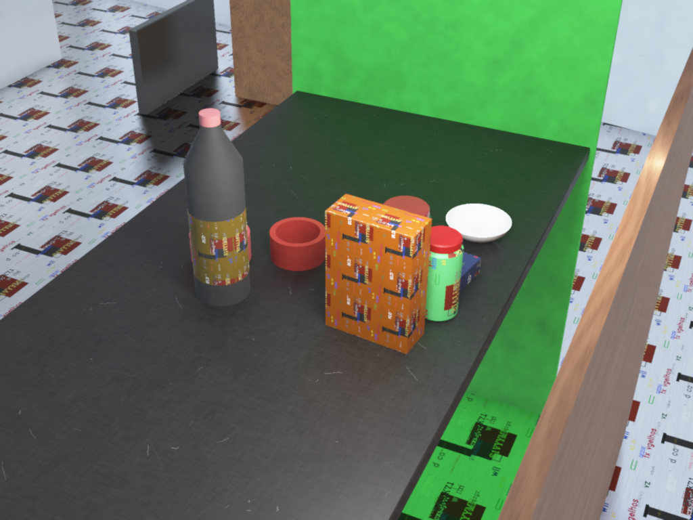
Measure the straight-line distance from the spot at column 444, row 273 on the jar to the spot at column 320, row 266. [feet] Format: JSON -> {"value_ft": 0.9}
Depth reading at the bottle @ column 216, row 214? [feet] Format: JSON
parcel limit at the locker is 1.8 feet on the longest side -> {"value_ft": 4.5}
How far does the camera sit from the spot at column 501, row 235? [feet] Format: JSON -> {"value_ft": 5.2}
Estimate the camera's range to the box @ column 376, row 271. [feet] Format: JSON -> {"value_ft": 4.3}
